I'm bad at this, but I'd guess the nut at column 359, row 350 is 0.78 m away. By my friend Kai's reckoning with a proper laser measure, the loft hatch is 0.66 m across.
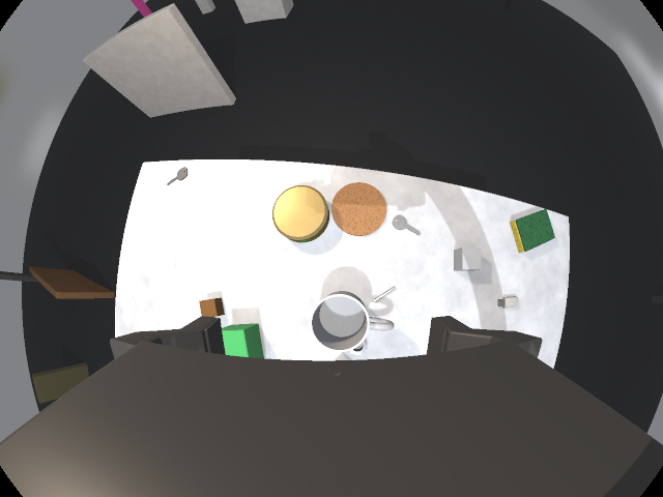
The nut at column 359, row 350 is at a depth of 0.35 m.
